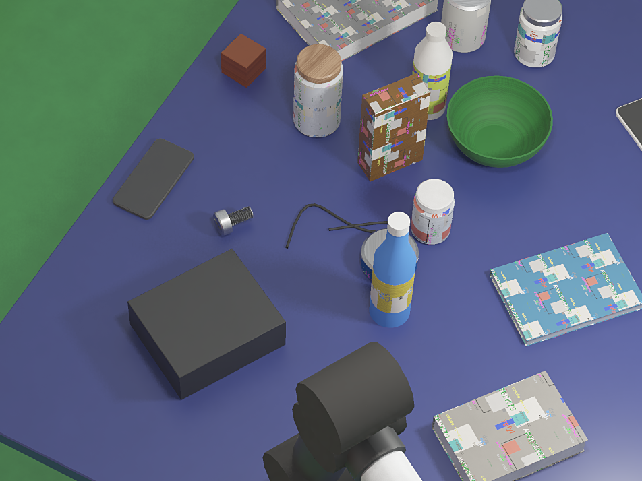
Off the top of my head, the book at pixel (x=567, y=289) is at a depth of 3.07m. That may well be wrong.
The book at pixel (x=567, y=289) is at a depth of 2.74m.
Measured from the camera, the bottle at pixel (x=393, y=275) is 2.59m away.
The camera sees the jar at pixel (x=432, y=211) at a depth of 2.72m.
